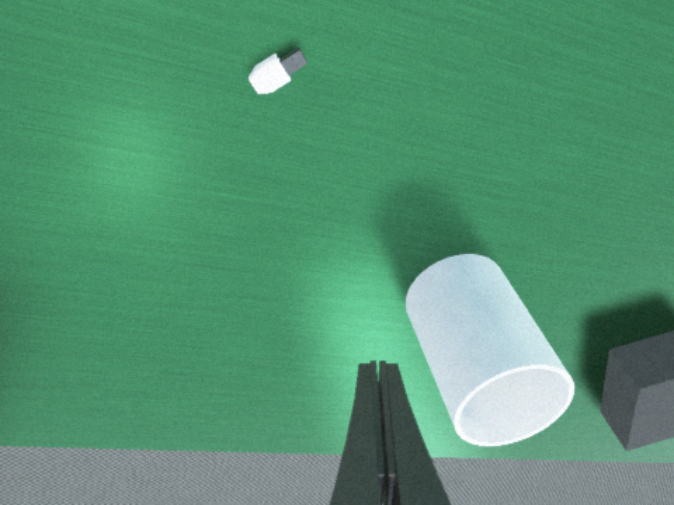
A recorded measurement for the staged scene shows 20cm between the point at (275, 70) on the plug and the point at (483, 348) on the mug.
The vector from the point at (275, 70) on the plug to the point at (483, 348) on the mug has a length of 20cm.
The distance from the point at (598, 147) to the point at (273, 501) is 207.4cm.
